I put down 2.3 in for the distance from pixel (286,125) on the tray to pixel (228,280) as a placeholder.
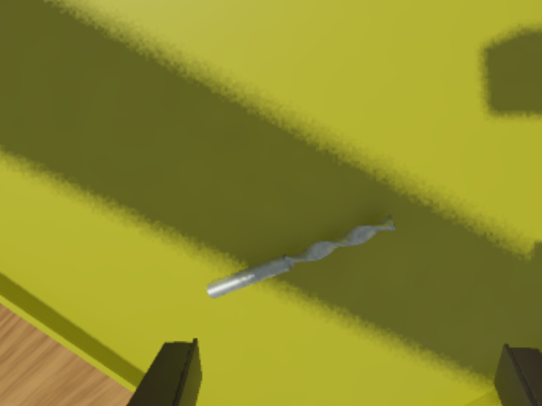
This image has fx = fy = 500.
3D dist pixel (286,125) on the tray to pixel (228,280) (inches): 2.9
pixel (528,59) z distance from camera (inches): 6.7
